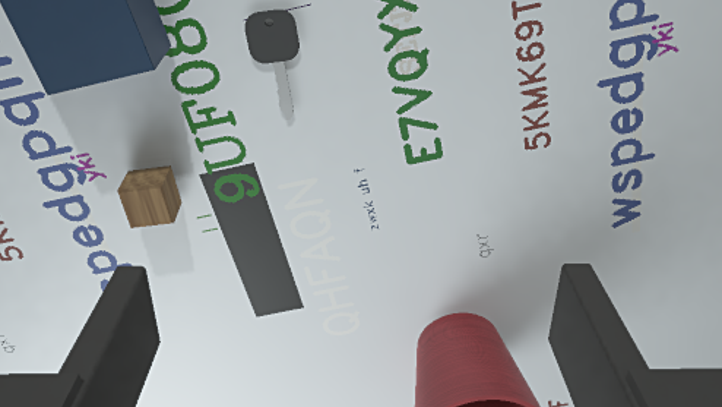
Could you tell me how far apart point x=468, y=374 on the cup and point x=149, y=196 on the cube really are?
~19.5 cm
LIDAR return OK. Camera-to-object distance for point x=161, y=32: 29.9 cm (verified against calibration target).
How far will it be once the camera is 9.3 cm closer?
20.6 cm
